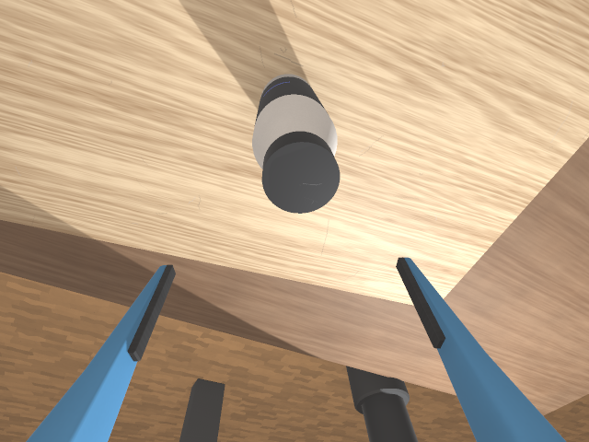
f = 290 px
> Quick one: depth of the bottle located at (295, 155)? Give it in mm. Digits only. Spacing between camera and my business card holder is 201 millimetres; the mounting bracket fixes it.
104
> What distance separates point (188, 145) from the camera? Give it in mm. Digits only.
233
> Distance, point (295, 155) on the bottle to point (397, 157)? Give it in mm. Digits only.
172
